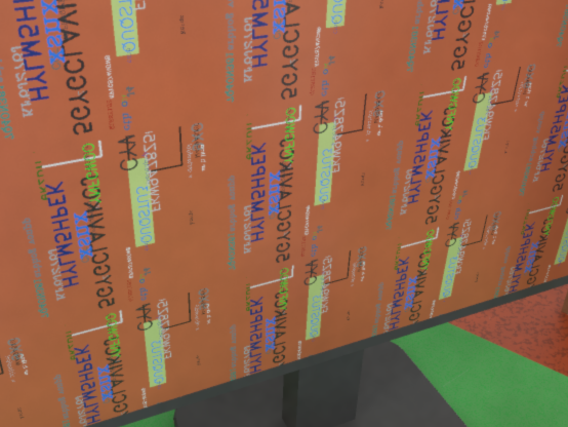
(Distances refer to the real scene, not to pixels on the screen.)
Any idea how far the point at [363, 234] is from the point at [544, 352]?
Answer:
159.1 centimeters.
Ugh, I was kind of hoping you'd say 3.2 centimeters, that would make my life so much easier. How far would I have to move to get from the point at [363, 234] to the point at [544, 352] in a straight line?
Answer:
159.1 centimeters.
